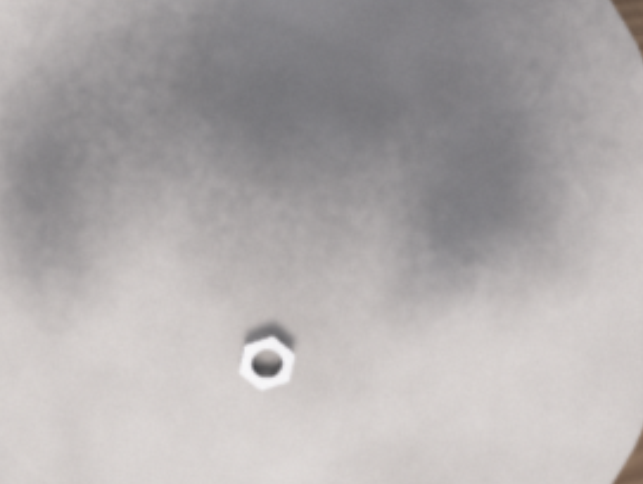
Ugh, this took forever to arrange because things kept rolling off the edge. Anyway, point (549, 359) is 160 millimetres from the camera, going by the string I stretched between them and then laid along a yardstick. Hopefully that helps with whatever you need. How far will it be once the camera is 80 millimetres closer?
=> 80 millimetres
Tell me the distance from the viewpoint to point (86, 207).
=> about 146 millimetres
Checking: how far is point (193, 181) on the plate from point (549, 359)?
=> about 101 millimetres
